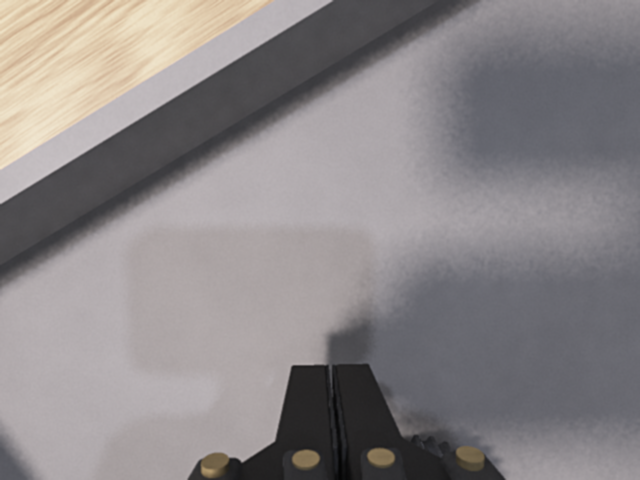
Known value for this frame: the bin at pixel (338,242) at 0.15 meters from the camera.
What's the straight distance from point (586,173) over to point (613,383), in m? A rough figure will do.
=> 0.07
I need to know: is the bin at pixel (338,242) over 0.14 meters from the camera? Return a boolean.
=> true
